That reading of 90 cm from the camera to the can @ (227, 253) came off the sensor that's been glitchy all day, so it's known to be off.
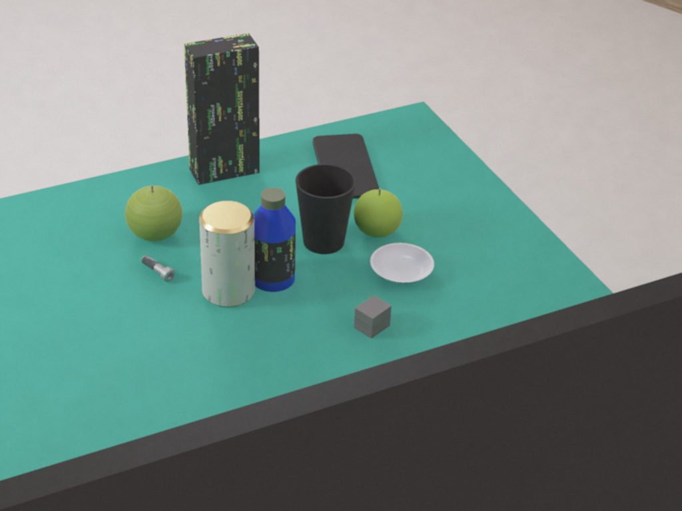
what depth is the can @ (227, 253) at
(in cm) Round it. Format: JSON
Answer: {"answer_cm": 162}
